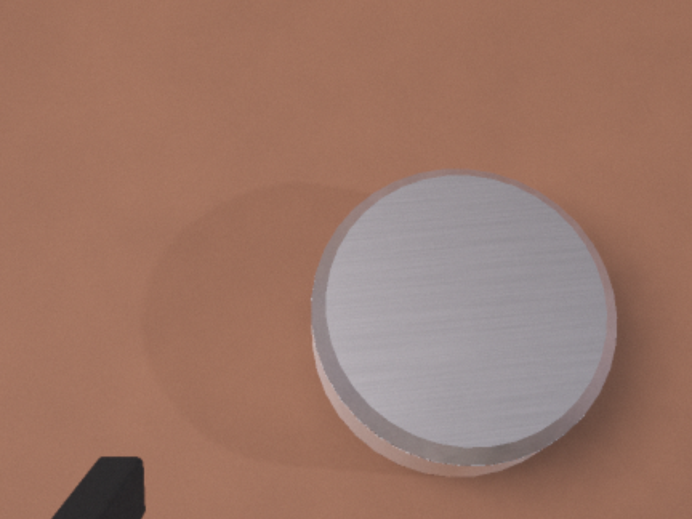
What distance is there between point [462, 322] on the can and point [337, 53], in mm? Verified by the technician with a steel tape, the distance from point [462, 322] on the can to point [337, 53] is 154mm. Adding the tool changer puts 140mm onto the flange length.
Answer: 154mm
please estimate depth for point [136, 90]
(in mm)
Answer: 396mm
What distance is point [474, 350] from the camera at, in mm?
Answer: 312mm
